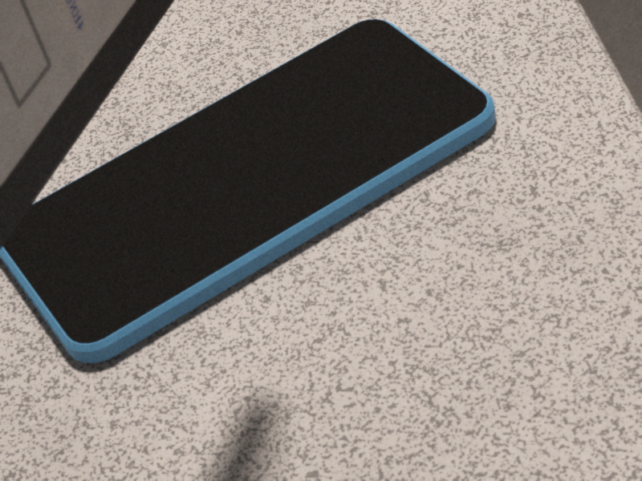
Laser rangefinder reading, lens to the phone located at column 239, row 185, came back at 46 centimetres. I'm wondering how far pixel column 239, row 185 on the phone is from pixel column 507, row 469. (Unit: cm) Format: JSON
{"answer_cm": 13.9}
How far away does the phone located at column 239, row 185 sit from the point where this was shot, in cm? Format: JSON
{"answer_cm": 46}
